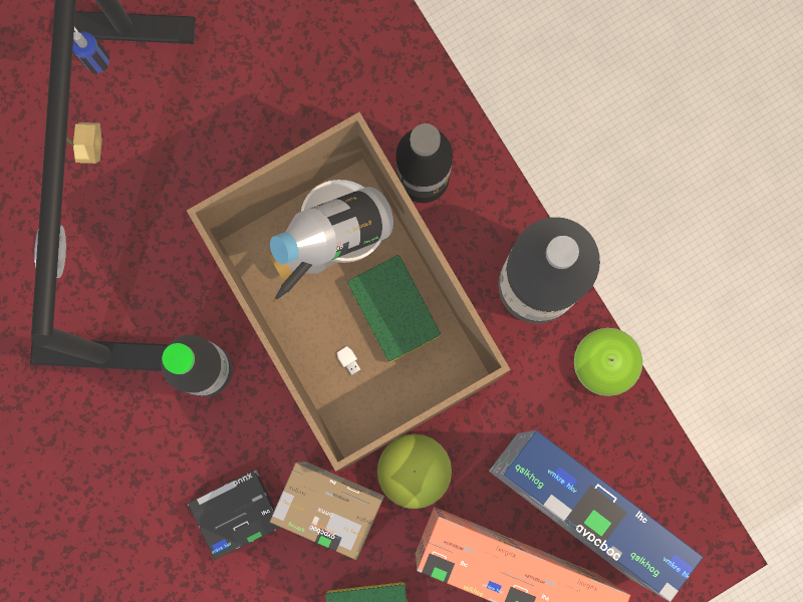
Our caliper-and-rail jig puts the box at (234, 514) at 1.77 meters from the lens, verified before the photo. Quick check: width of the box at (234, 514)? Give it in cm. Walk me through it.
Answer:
Depth ≈ 177.0 cm (your figure)
Edges: (201, 531), (269, 497)
Span in pixels = sqrt((269 - 201)^2 + (531 - 497)^2) = 76 px
Focal length ≈ 1640 px
True span = depth * span in pixels / focal length = 177.0 * 76 / 1640 = 8.2 cm
